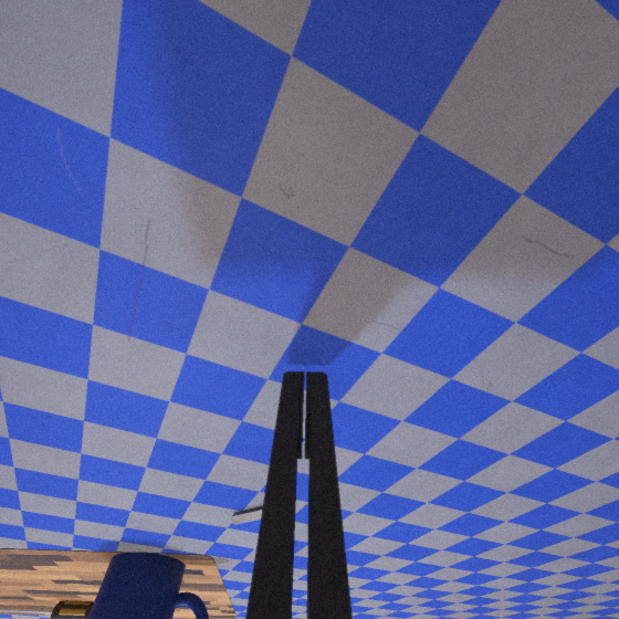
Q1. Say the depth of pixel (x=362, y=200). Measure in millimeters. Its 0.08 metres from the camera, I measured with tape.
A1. 80 millimetres.

